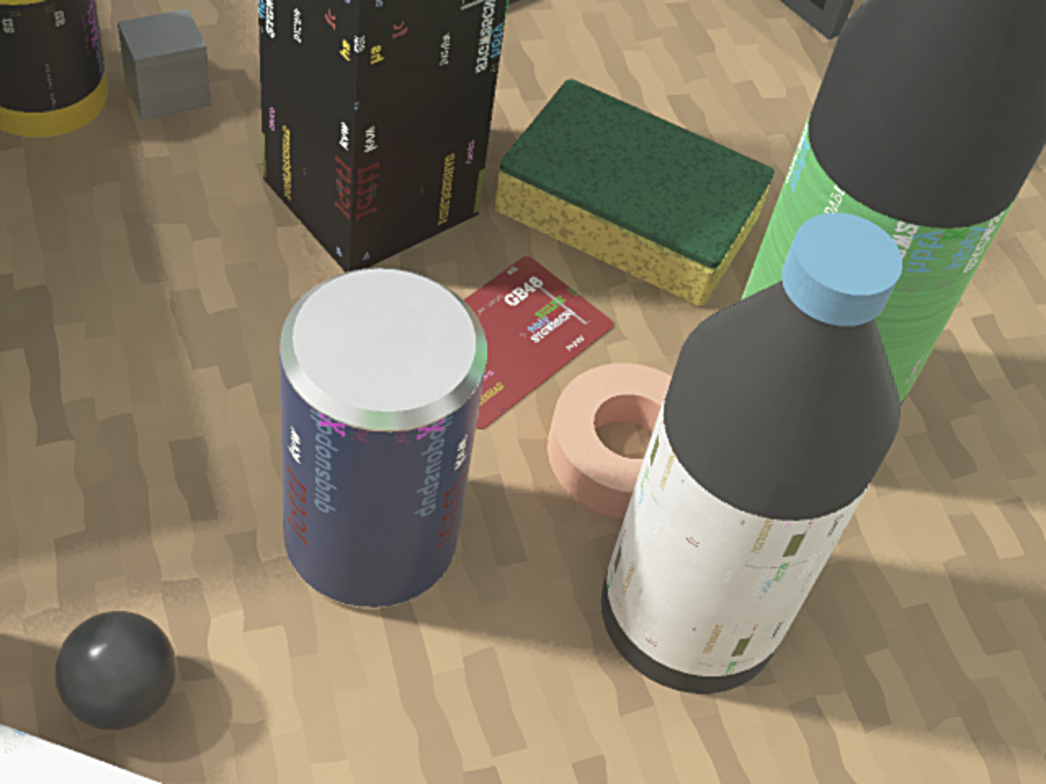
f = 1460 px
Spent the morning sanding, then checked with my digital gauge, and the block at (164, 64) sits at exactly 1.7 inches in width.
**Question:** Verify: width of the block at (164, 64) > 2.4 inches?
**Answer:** No

